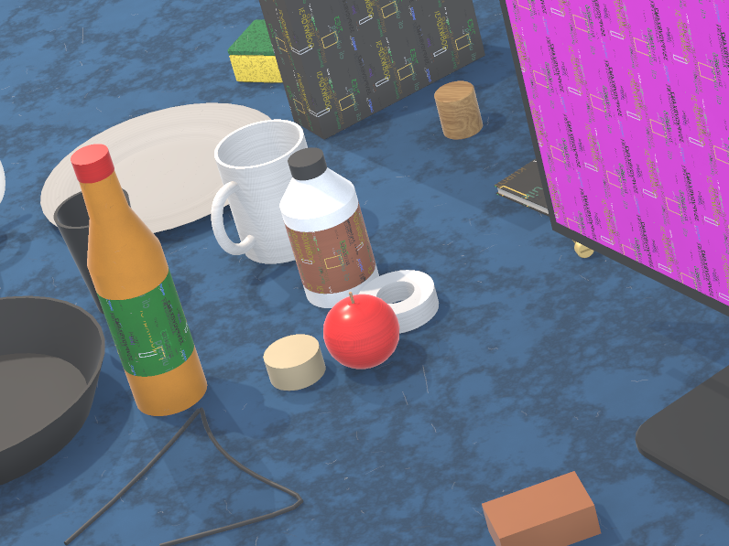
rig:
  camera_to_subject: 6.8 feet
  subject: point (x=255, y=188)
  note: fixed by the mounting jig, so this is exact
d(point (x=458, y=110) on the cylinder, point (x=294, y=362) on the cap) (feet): 1.2
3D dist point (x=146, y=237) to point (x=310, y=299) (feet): 0.7
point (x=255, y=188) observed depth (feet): 6.8
